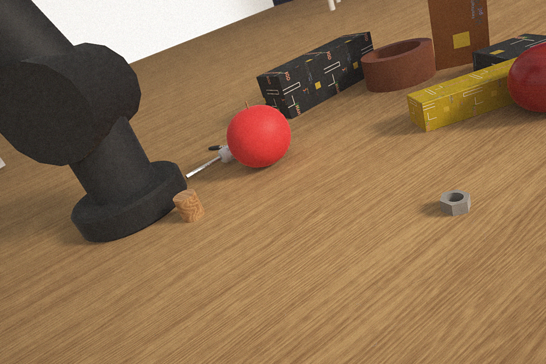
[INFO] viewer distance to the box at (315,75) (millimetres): 618
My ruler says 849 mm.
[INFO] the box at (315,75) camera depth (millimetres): 849
